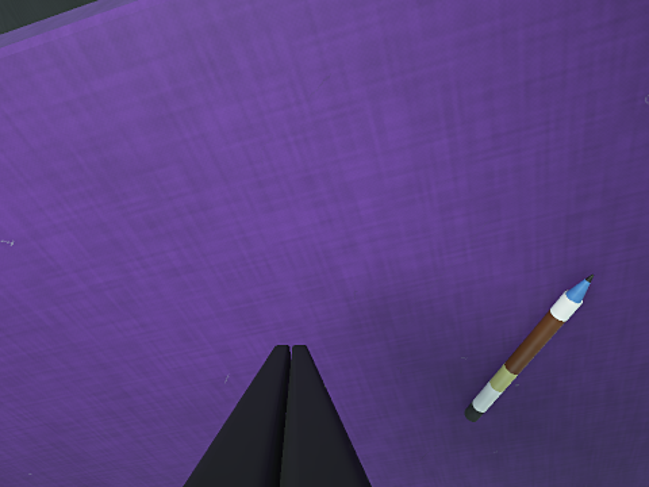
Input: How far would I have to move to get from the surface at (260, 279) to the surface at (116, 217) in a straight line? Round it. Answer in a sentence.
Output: Measured in 3D, the distance from the surface at (260, 279) to the surface at (116, 217) is 5 cm.
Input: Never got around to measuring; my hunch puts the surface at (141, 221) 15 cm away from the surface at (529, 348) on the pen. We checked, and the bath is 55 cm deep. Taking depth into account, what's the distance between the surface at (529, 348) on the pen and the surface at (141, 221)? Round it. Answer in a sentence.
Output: Measured in 3D, the distance from the surface at (529, 348) on the pen to the surface at (141, 221) is 16 cm.
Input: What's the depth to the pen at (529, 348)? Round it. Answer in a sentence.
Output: The pen at (529, 348) has a depth from the camera of 20 cm.
